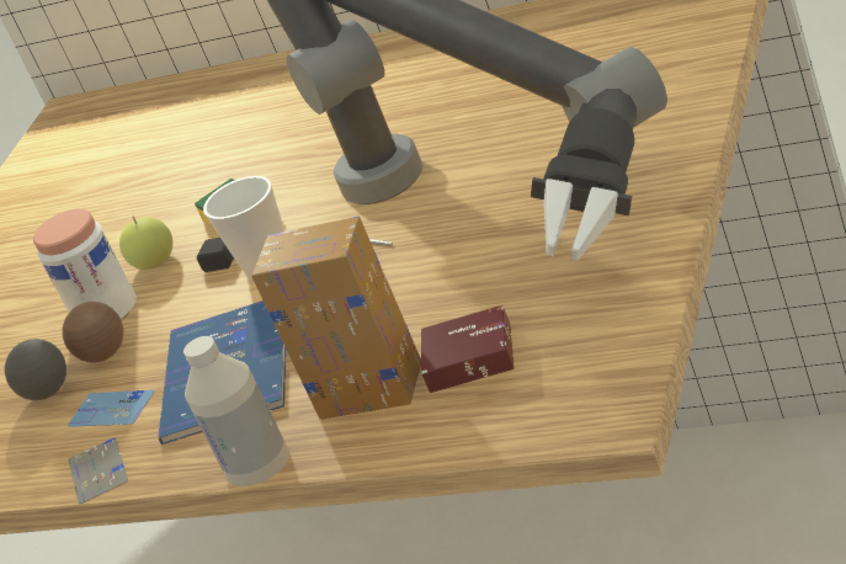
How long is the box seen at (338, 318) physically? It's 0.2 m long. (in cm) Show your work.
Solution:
True span = 20.0 cm (your figure)
Answer: 20.0 cm
